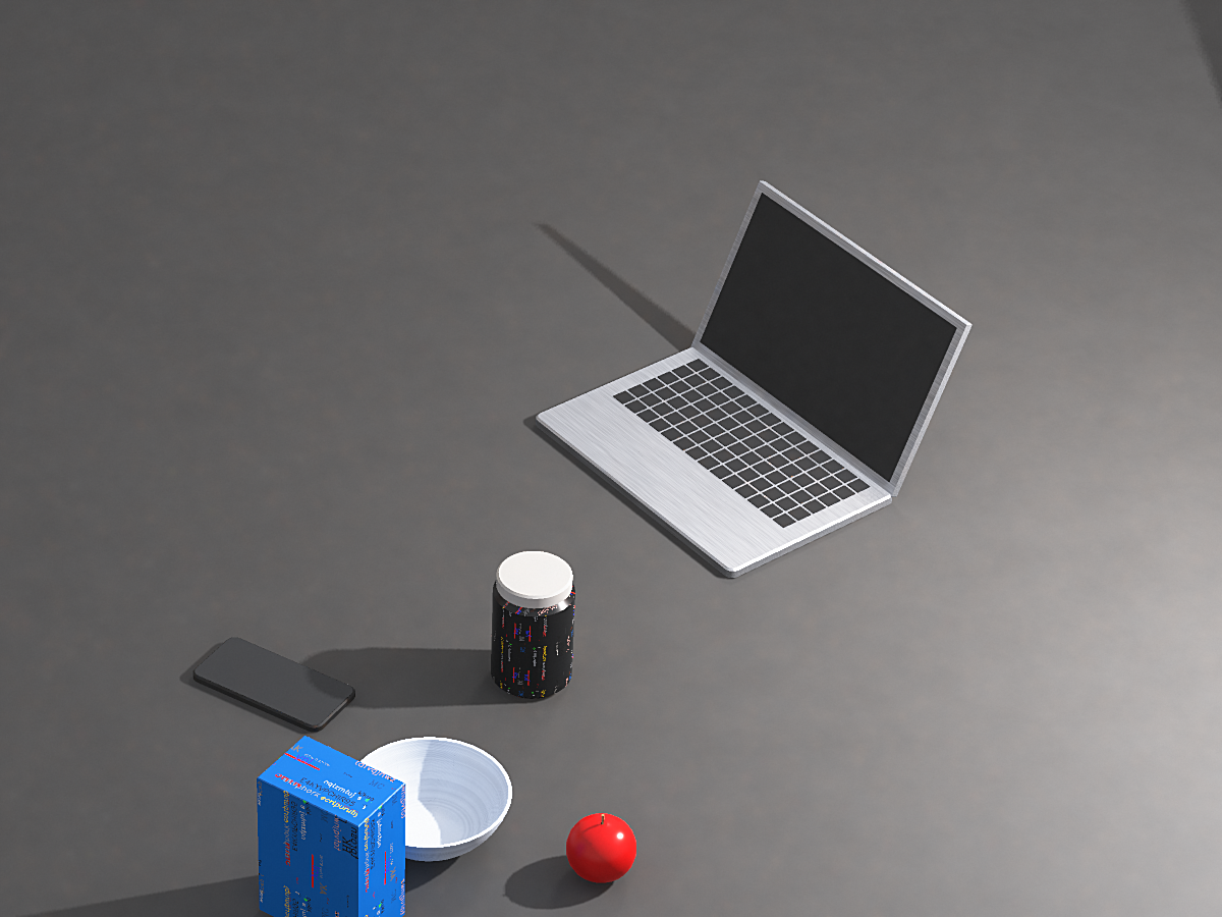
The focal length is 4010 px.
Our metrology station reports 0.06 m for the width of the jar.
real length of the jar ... 0.11 m
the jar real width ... 0.06 m
